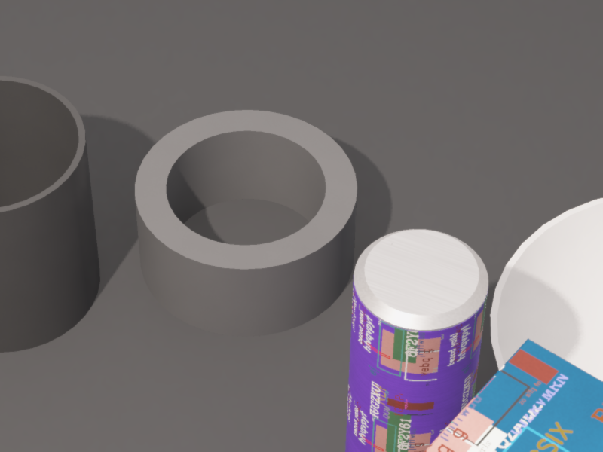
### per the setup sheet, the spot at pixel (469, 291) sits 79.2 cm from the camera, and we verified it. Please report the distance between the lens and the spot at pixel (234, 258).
about 93.3 cm

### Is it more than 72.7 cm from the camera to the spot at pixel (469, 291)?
yes

